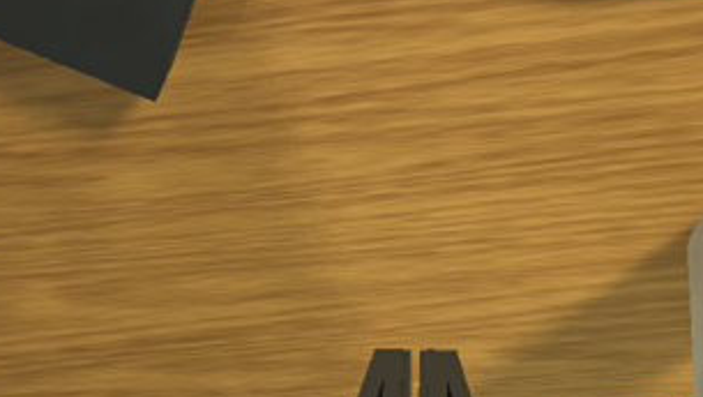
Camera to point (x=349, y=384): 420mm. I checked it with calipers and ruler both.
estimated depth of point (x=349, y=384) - 420mm.
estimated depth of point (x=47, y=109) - 357mm.
